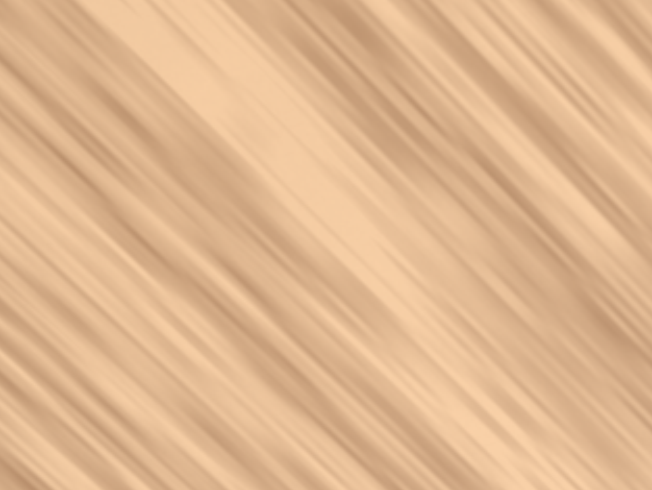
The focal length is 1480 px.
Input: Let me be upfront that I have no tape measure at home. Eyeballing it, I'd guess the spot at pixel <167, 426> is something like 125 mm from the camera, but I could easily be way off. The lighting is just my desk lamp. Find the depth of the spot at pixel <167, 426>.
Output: 220 mm.
